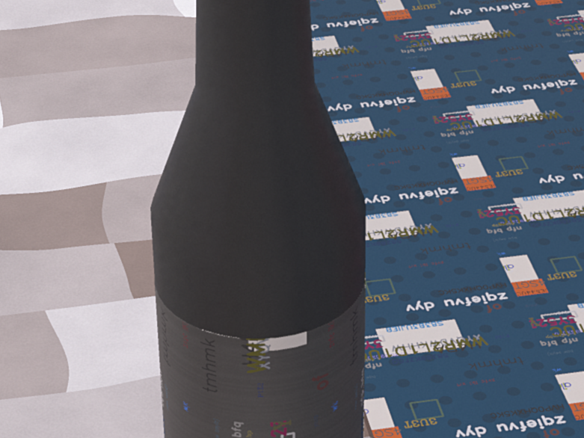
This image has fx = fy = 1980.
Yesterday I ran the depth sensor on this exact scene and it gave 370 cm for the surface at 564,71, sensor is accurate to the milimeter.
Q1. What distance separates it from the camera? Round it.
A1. 370 cm

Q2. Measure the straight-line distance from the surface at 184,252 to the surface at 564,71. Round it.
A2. 303 cm

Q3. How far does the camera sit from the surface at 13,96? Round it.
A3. 121 cm

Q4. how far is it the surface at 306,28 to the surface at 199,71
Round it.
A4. 4 cm

